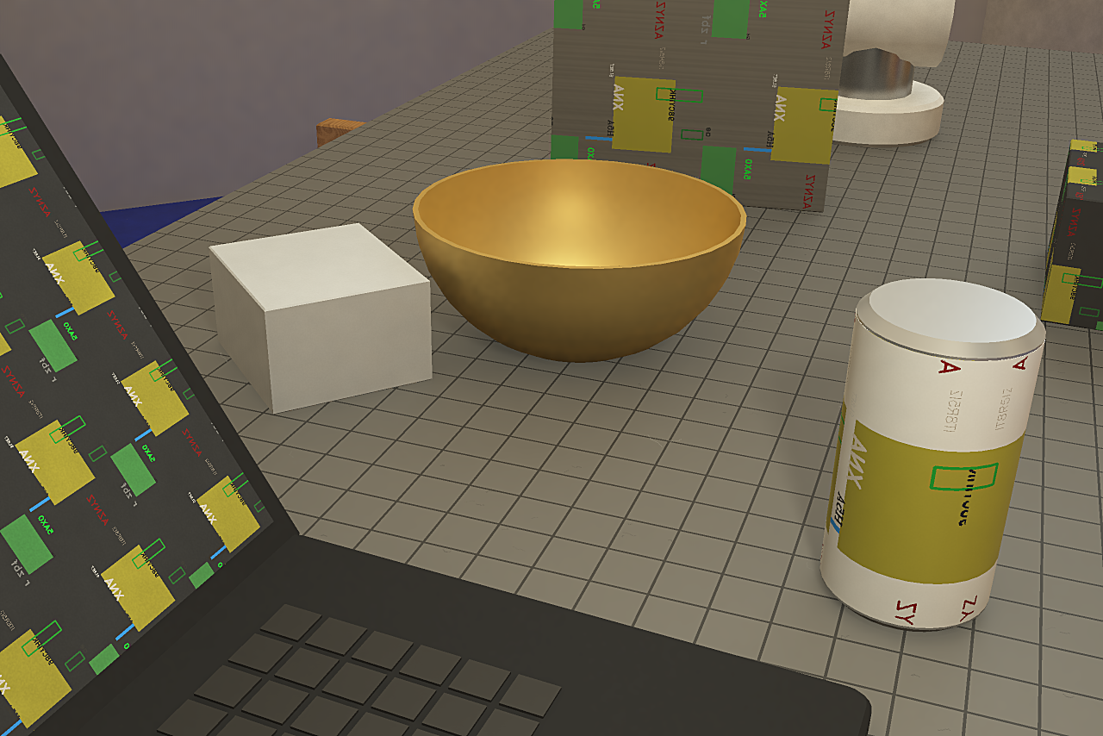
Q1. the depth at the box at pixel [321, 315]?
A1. Close to 61 cm.

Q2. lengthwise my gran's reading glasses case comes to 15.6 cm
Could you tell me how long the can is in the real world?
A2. It's 13.3 cm long.

